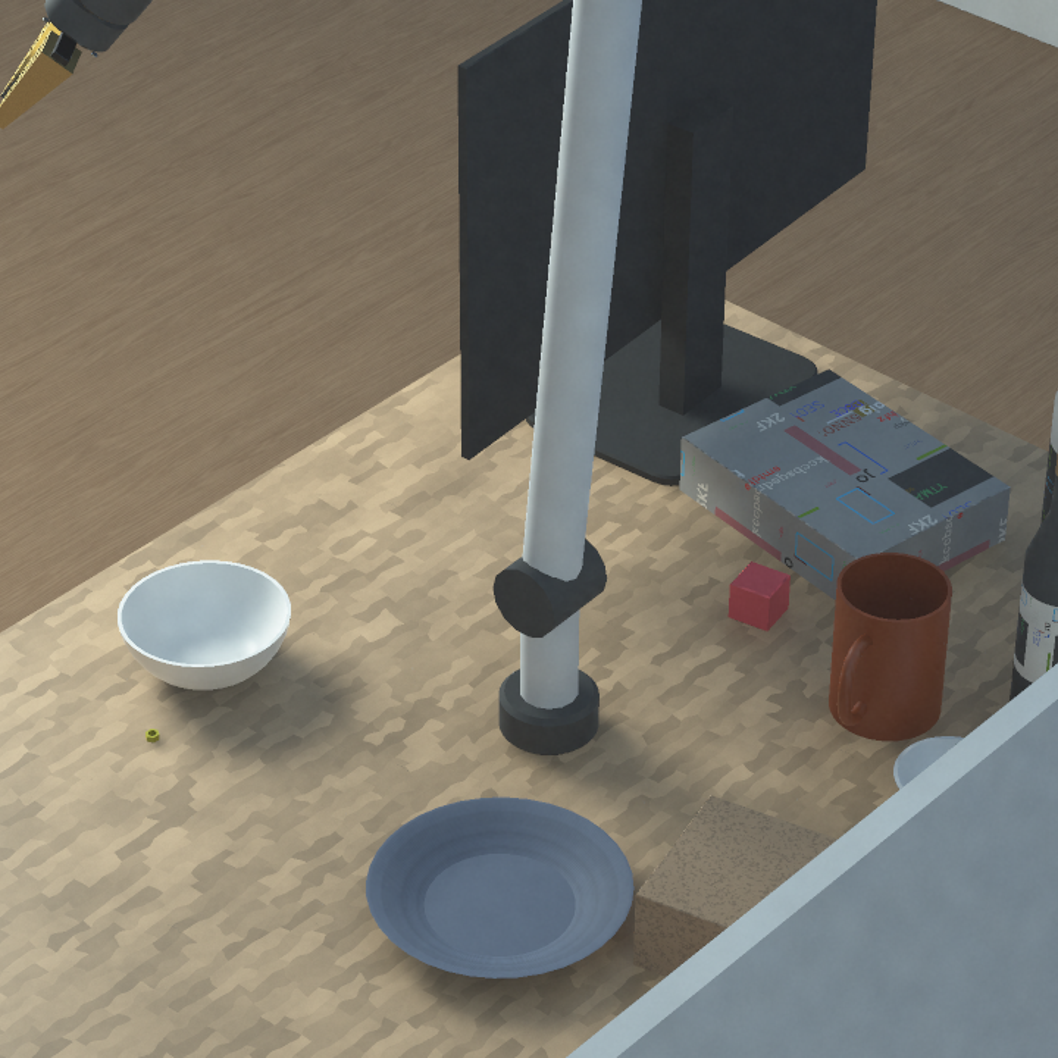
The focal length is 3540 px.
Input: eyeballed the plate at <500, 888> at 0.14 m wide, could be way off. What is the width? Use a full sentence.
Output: The width of the plate at <500, 888> is 0.18 m.
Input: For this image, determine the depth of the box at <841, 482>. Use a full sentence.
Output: The distance from the camera to the box at <841, 482> is 2.79 m.
